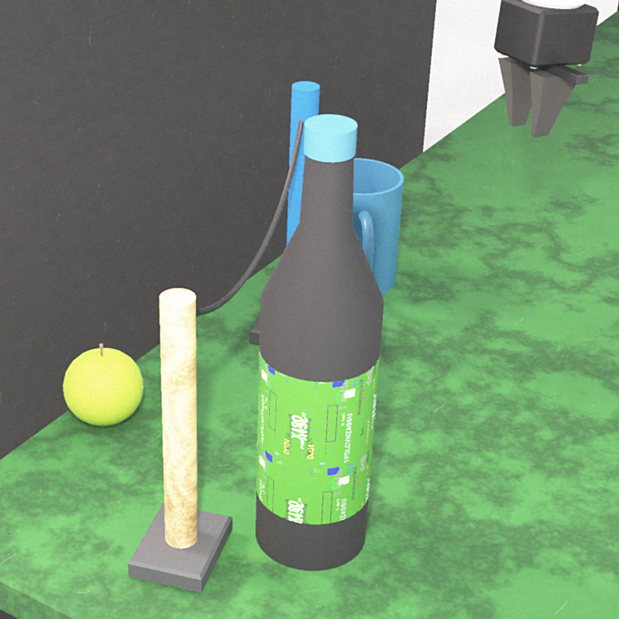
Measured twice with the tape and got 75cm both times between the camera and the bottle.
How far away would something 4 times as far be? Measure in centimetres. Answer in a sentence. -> That comes to 300cm.
